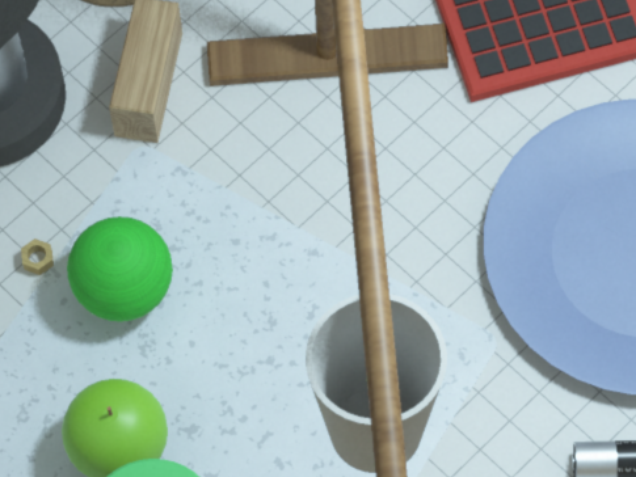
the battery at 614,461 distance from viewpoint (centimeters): 166
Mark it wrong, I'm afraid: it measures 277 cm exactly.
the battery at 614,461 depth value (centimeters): 277
